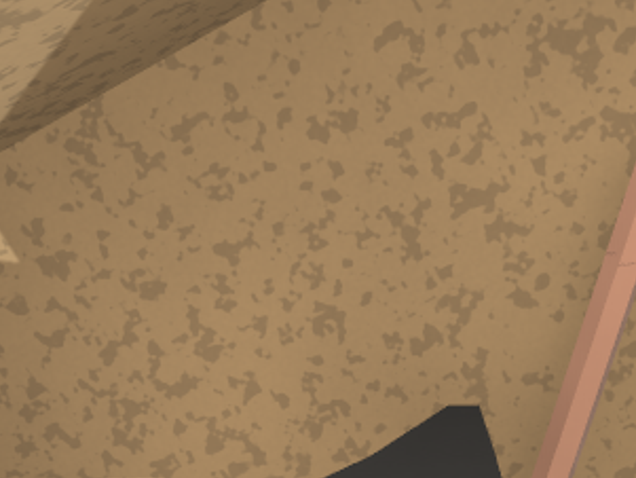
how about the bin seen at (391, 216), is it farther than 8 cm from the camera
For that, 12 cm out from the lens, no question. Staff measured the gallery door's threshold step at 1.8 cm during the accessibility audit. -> yes
